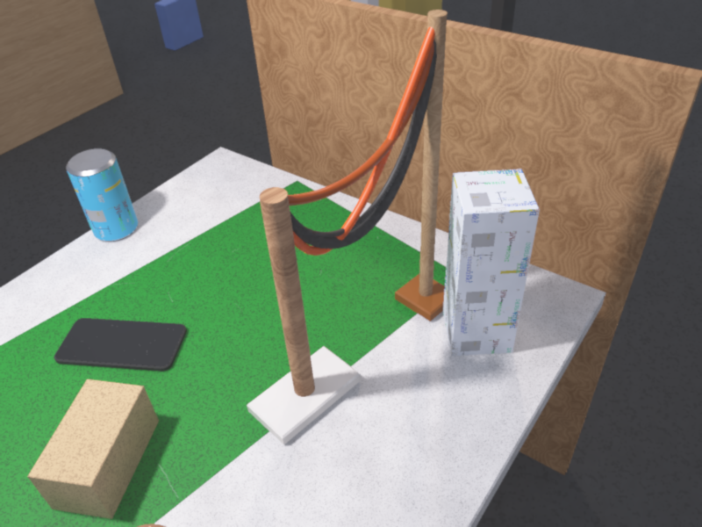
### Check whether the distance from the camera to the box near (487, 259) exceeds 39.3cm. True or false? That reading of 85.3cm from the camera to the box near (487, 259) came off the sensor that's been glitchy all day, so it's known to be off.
true

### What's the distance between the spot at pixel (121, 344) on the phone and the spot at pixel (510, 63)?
61.6cm

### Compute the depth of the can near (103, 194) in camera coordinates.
85.8cm

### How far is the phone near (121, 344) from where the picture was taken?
74.9cm

